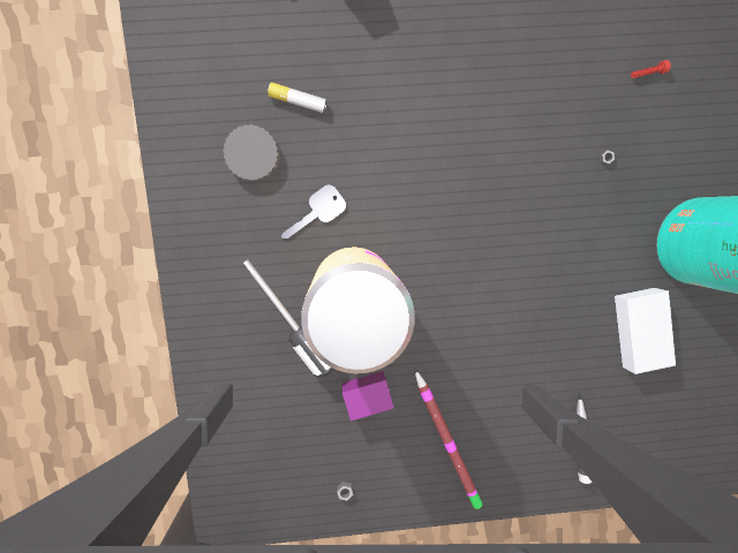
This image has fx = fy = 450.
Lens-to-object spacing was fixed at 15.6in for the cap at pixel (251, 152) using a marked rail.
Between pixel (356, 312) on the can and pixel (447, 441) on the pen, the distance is 9in.
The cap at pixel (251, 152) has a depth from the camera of 15.6in.
